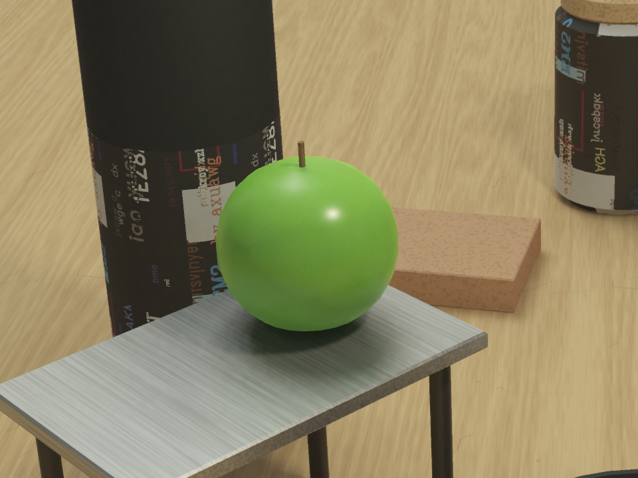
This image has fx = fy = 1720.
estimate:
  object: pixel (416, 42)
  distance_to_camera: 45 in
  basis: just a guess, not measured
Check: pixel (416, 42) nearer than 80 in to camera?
Yes
